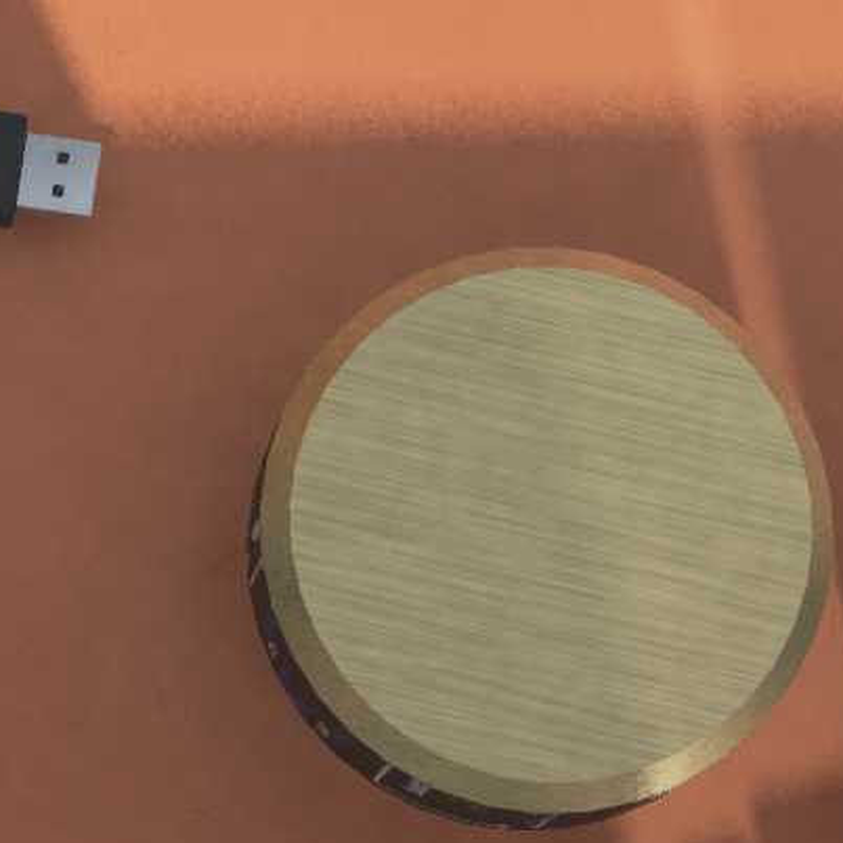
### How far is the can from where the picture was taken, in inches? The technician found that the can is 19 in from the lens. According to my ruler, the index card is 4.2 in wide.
19 in

